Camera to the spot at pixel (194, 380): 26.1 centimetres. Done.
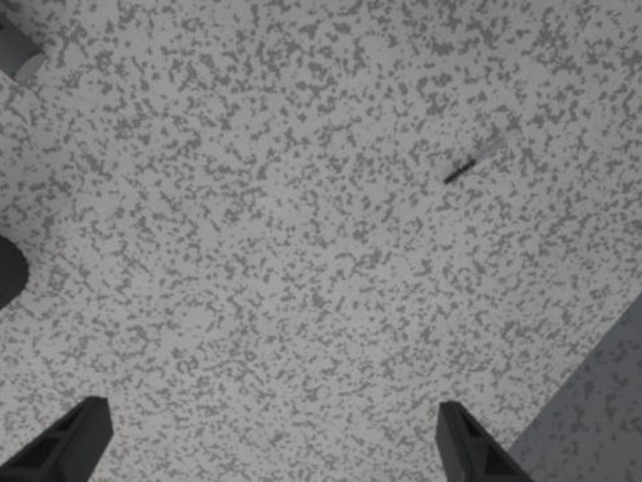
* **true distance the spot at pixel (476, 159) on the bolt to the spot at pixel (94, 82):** 17.4 centimetres
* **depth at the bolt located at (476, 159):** 21.8 centimetres
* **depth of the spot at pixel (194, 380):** 26.1 centimetres
